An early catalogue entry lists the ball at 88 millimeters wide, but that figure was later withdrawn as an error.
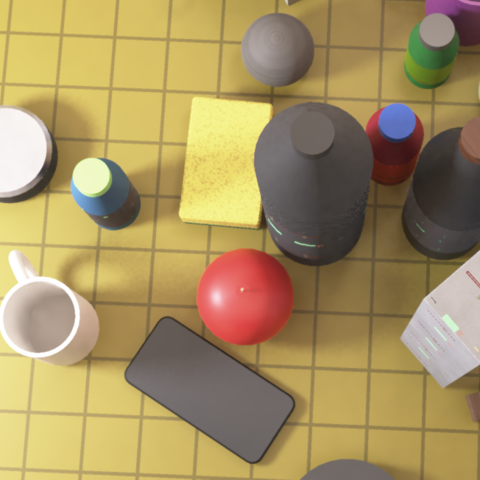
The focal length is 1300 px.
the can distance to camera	1154 millimeters
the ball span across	65 millimeters
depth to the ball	1143 millimeters
